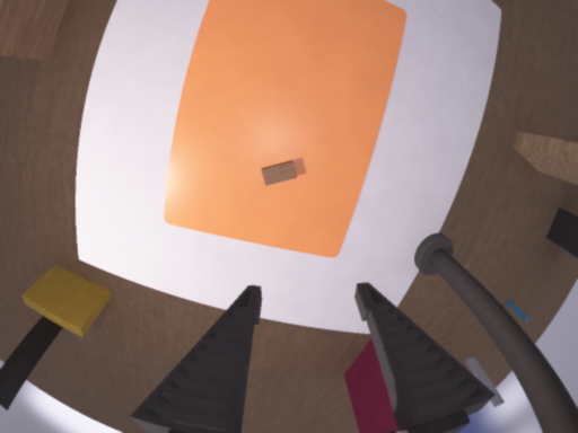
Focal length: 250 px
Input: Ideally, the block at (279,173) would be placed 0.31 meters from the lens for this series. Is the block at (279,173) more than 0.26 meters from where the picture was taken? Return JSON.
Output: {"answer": true}
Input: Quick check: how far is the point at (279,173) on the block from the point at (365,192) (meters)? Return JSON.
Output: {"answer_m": 0.15}
